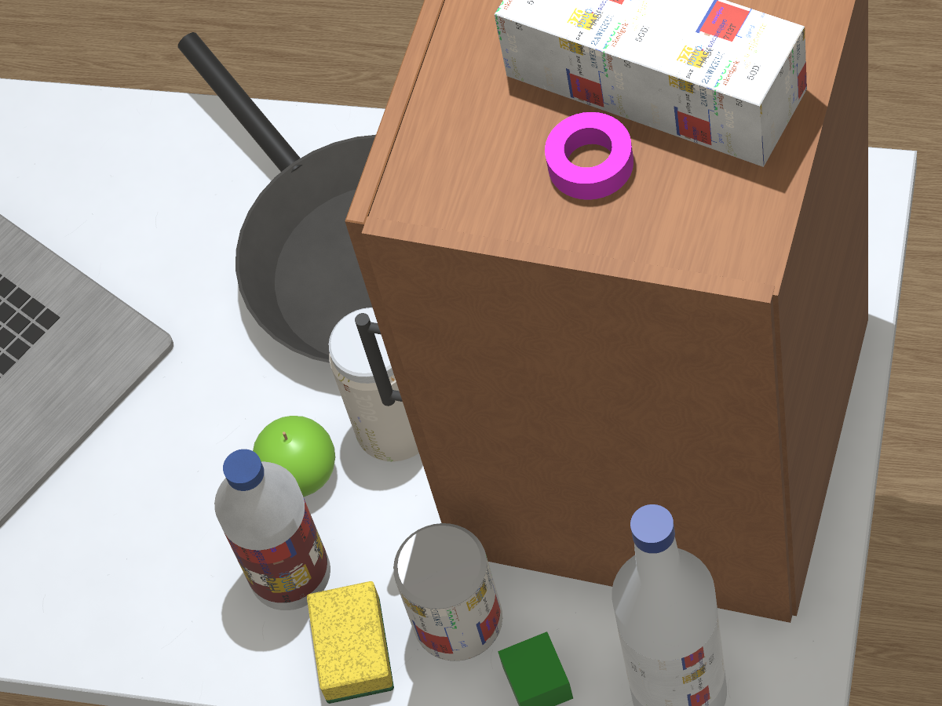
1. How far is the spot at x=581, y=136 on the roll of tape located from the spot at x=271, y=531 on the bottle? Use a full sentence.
Taking depth into account, the spot at x=581, y=136 on the roll of tape and the spot at x=271, y=531 on the bottle are 0.47 m apart.
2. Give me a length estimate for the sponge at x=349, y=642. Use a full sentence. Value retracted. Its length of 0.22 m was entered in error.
Along its longest axis, the sponge at x=349, y=642 measures 0.09 m.
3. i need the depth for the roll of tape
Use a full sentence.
Seen from the camera, the roll of tape lies at a depth of 1.71 m.
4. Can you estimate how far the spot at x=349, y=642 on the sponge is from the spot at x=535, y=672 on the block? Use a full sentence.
The vector from the spot at x=535, y=672 on the block to the spot at x=349, y=642 on the sponge has a length of 0.15 m.
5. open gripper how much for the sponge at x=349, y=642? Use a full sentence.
The sponge at x=349, y=642 has a width of 0.06 m.
